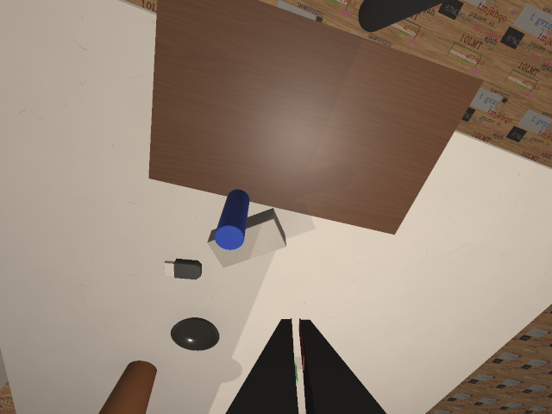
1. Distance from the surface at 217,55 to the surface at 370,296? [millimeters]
395 millimeters
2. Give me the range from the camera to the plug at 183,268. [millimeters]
353 millimeters
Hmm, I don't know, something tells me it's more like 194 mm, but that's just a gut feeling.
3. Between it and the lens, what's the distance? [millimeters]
353 millimeters
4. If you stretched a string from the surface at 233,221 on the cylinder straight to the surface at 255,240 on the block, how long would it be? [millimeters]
77 millimeters
